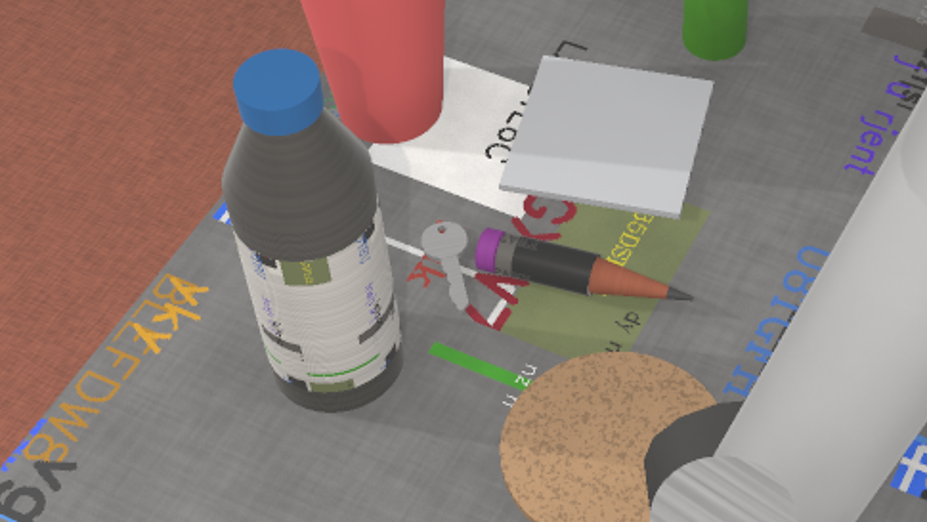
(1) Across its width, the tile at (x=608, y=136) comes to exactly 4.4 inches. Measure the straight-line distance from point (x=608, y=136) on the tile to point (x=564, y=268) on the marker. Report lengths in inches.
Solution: 4.8 inches
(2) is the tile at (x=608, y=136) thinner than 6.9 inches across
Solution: yes
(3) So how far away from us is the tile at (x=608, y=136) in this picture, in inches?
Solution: 45.3 inches
